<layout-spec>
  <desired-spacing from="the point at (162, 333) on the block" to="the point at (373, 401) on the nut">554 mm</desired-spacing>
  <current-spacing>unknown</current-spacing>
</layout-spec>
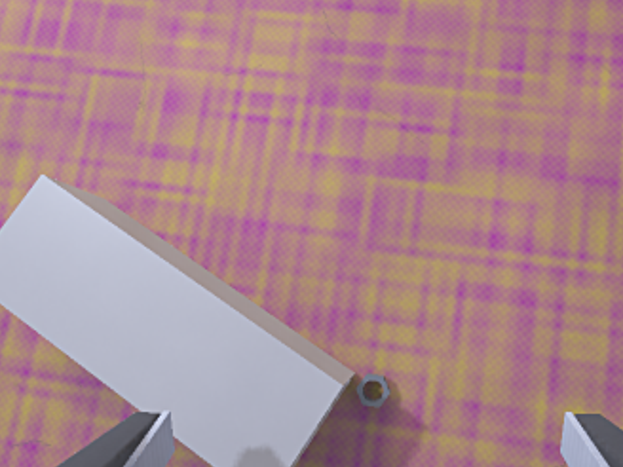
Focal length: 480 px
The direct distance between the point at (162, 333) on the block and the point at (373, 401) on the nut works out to 68 mm.
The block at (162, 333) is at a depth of 142 mm.
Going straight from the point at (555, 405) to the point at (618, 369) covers 24 mm.
